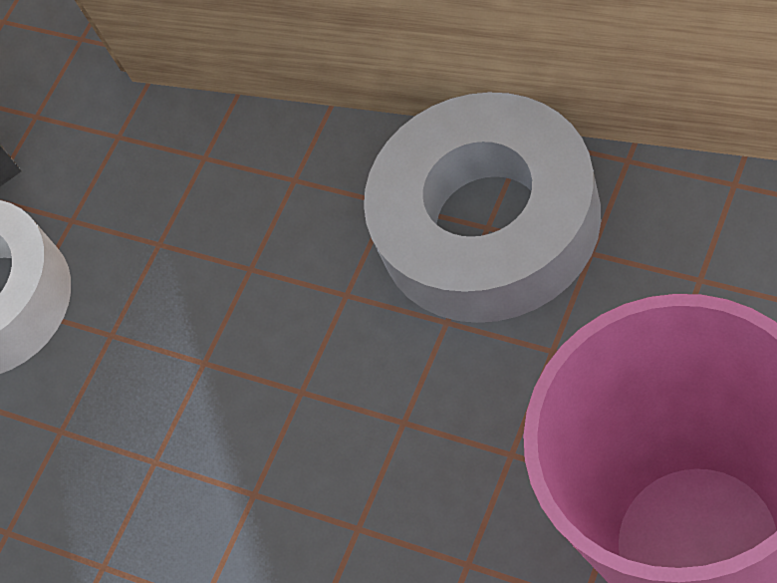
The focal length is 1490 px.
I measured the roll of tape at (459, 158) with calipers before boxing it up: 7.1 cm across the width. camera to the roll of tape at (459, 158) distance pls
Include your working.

True size ≈ 7.1 cm, as given
Edges: (369, 233), (595, 181)
Size in the image = √((595 − 369)² + (233 − 181)²) = 232 px
Distance from the camera = focal length × true size ÷ size in the image = 1490 × 7.1 ÷ 232 = 45.6 cm
